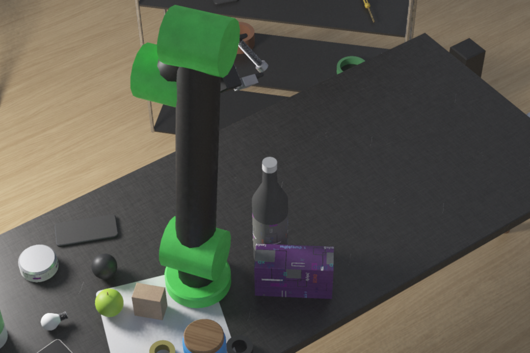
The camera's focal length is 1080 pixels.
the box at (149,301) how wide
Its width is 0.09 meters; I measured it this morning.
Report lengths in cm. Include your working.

Physical size ≈ 9.0 cm (as stated)
So the width is 9.0 cm.
